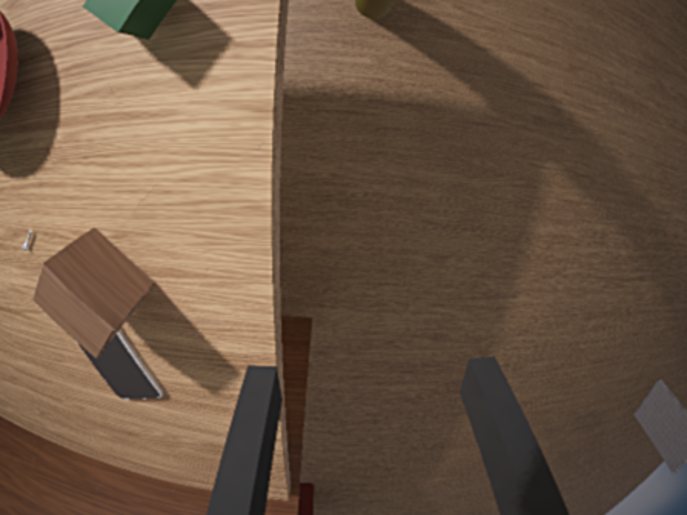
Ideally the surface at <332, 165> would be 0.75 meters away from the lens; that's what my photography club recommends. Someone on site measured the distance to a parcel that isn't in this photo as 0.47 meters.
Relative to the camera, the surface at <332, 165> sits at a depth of 0.86 meters.
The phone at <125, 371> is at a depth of 0.3 meters.
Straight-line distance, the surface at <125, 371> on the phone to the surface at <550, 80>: 1.13 meters.
